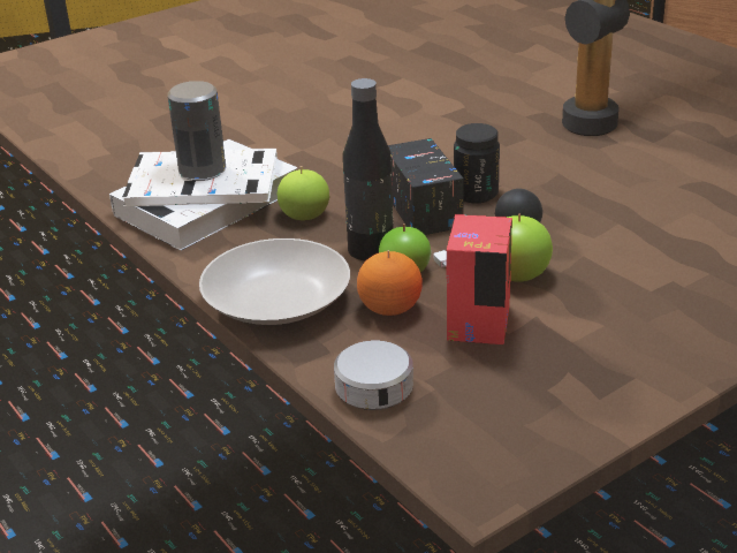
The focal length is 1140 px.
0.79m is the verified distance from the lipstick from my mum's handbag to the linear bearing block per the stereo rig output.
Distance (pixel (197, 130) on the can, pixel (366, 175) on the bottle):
0.27m
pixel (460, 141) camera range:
1.53m
